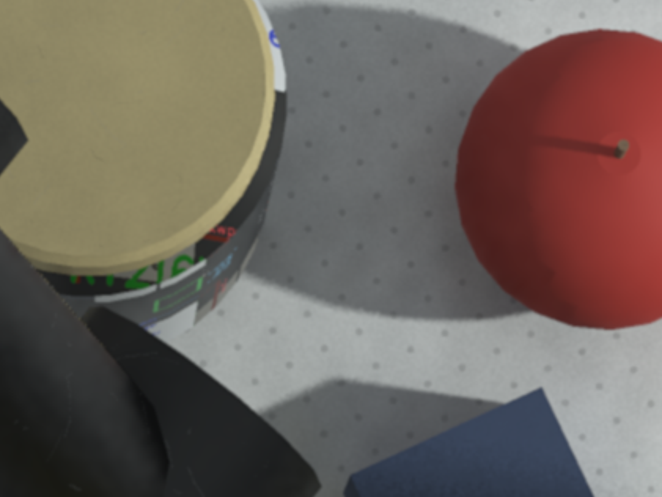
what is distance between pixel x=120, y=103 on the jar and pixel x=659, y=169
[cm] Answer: 13.5 centimeters
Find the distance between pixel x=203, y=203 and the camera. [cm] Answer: 131.4 centimeters
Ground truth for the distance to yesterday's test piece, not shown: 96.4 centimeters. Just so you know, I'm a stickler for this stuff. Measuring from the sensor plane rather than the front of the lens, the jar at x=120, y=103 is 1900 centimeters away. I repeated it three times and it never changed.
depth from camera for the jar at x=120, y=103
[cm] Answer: That 1900 centimeters doesn't fit this picture. I'd estimate 131.6 centimeters.
